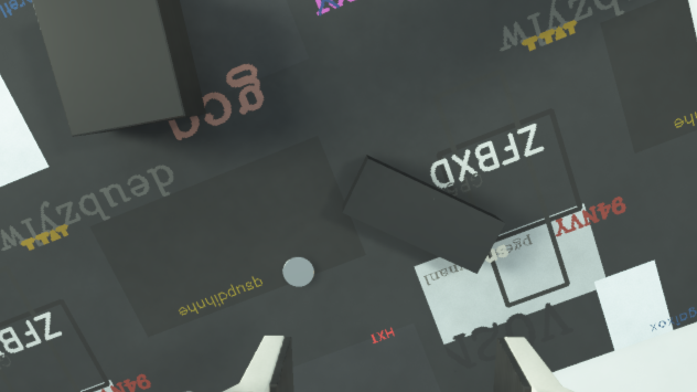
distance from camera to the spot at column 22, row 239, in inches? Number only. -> 12.5
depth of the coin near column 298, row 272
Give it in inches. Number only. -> 12.7
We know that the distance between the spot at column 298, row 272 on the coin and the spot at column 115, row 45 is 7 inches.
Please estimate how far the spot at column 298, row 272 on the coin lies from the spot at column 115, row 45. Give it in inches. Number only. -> 7
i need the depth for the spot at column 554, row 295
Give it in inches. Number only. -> 13
